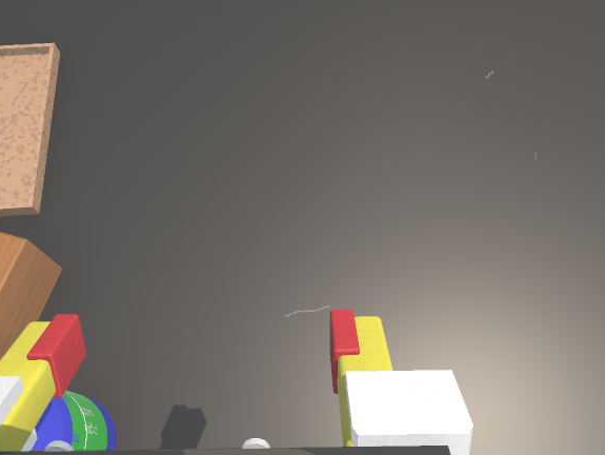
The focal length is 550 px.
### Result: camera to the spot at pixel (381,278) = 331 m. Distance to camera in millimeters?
About 331 mm, going by the photo. Is 331 m a typo?

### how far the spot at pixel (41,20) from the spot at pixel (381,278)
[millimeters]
roughly 315 mm

